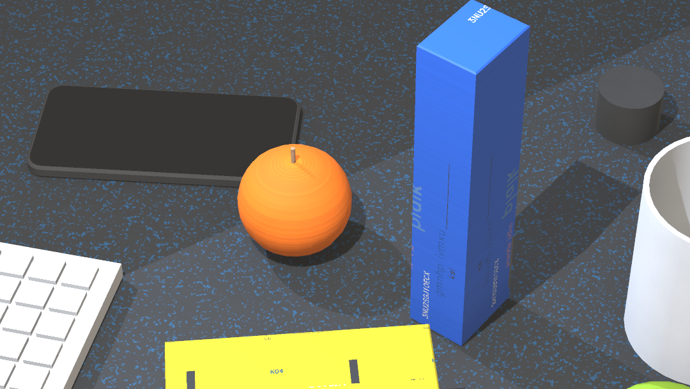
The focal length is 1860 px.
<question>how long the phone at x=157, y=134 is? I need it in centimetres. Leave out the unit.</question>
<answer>15.7</answer>
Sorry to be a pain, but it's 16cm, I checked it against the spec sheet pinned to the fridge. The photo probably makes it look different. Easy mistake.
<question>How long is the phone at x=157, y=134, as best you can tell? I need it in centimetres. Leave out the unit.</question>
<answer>16</answer>
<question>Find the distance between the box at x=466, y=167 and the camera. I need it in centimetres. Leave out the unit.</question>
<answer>93.4</answer>
